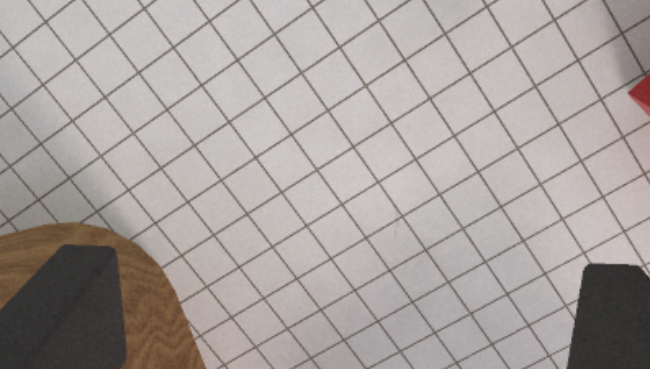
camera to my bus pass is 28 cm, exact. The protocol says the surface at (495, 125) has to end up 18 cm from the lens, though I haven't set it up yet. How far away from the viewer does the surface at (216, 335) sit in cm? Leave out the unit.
18.4
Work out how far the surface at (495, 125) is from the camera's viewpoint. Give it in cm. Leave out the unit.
15.3
